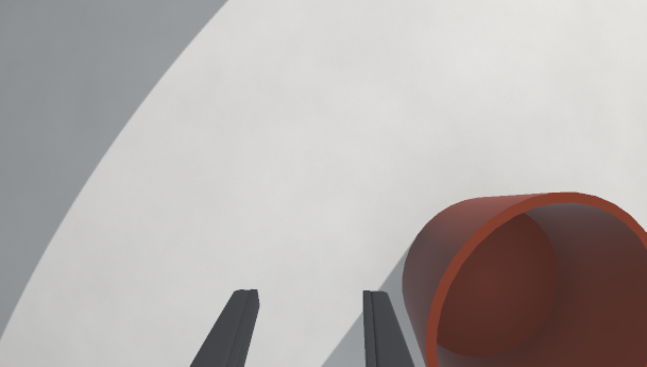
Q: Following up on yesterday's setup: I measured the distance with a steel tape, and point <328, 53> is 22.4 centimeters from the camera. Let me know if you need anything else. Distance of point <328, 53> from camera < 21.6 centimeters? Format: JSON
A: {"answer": false}
